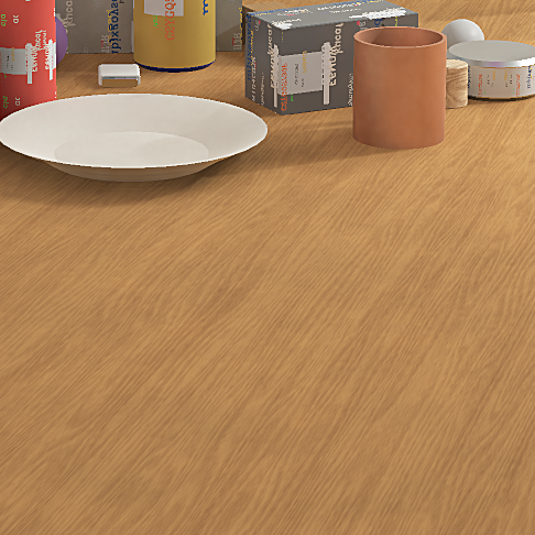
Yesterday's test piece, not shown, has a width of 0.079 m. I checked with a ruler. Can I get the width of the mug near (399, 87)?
0.07 m
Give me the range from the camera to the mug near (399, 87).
1.79 m
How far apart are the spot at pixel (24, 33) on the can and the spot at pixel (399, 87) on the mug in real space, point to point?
0.3 m
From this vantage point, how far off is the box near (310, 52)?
1.9 m
